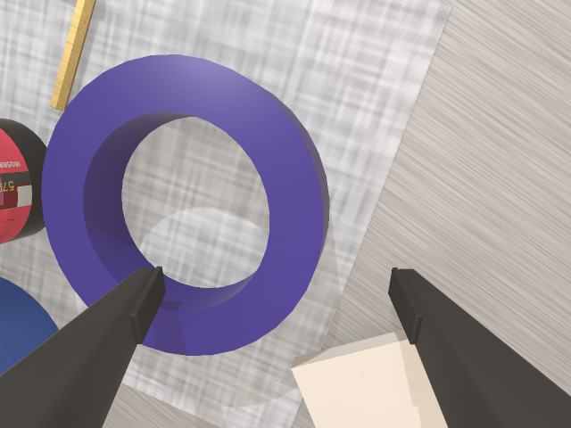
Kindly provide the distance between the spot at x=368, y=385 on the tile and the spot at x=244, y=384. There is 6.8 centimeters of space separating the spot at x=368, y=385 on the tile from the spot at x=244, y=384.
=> 6.8 centimeters.
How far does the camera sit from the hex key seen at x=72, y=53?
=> Approximately 17.6 centimeters.
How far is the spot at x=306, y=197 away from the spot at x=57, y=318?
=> Approximately 17.4 centimeters.
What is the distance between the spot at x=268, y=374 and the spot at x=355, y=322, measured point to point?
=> Approximately 5.6 centimeters.
